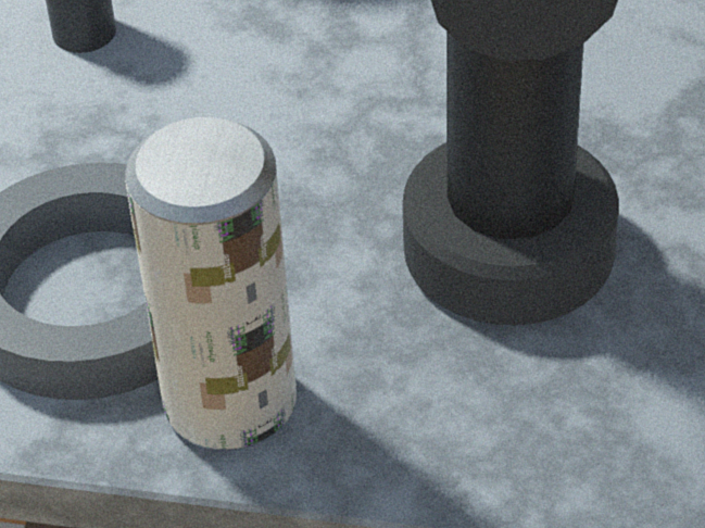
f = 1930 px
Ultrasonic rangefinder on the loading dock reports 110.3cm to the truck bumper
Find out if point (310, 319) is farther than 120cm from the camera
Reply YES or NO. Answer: NO.
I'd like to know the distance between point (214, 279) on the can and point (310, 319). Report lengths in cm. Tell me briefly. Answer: Taking depth into account, point (214, 279) on the can and point (310, 319) are 12.6cm apart.
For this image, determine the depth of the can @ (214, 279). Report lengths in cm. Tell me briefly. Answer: The distance from the camera to the can @ (214, 279) is 67.8cm.
